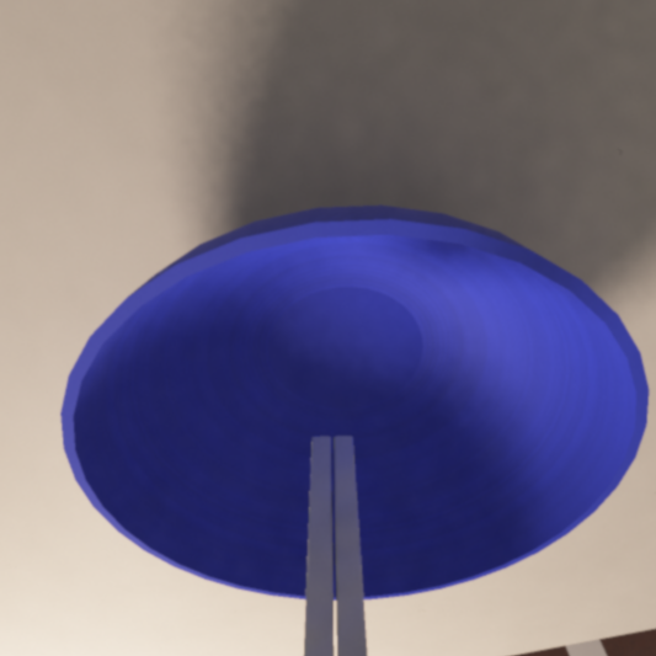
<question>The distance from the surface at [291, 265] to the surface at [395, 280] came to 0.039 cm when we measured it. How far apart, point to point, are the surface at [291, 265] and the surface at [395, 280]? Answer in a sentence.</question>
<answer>I think there's been a mix-up: it looks like 0.039m, not 0.039 cm.</answer>
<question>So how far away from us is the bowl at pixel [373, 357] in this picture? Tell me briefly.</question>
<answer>Estimated at 0.174m.</answer>
